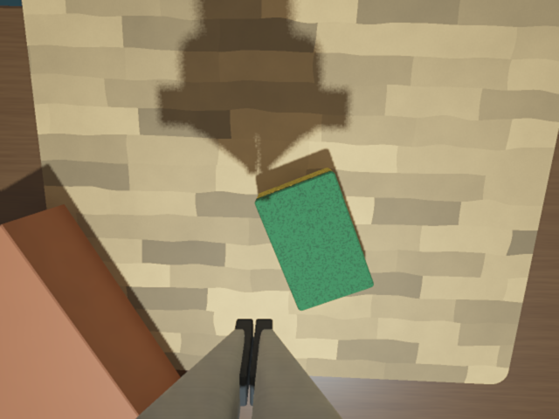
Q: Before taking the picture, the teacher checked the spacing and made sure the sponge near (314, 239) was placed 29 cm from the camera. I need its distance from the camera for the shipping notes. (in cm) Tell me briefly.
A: The depth is 29 cm.
